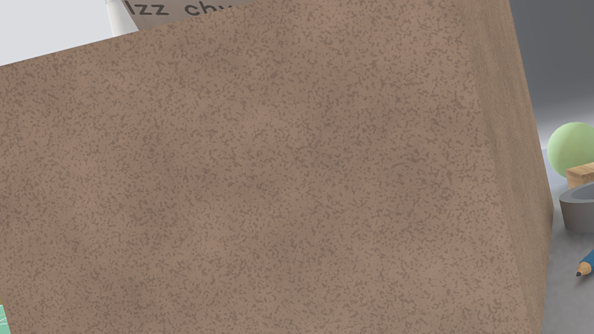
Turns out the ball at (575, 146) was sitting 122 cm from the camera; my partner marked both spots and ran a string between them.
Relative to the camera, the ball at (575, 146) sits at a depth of 122 cm.
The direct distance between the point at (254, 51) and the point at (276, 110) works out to 4 cm.
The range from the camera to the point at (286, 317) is 71 cm.
